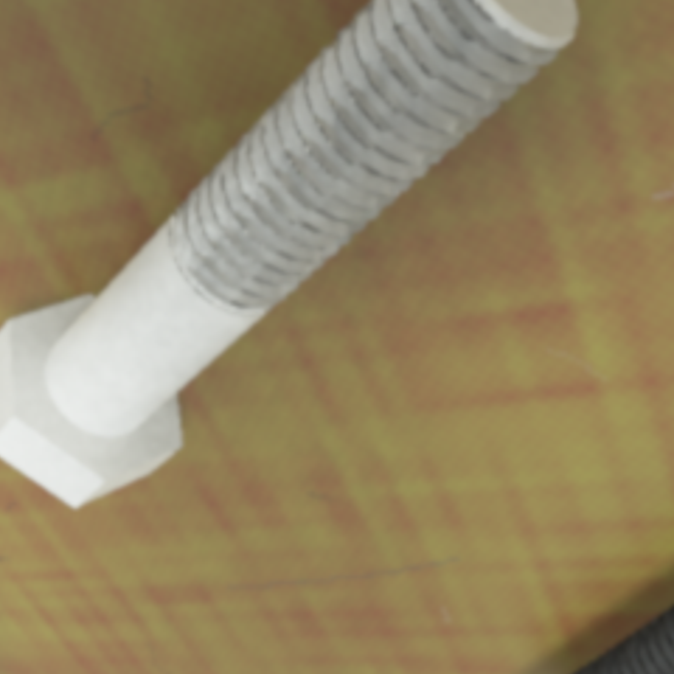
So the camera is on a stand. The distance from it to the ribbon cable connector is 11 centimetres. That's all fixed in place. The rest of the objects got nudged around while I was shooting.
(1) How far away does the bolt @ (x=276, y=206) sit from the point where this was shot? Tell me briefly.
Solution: Looks like 8.2 centimetres.
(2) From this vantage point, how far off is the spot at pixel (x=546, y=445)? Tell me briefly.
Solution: Somewhere near 10.7 centimetres.
